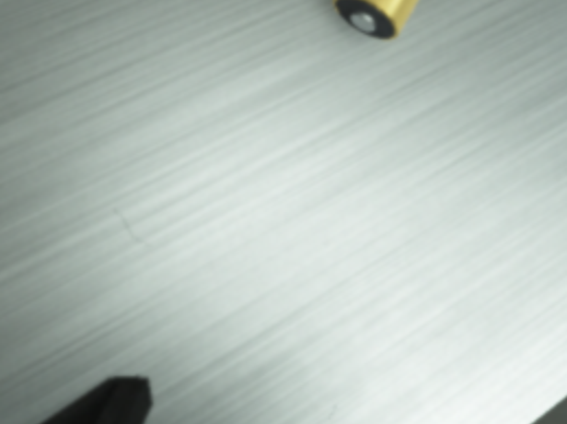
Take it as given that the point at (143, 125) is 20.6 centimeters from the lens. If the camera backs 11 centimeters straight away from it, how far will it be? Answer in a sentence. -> It works out to 31.6 centimeters.
